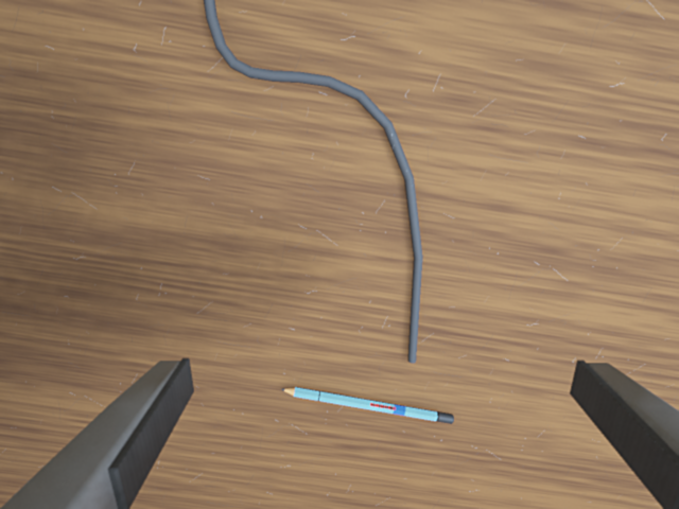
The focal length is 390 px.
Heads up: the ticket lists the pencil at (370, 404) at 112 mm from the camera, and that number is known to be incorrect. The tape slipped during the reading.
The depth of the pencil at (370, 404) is 290 mm.
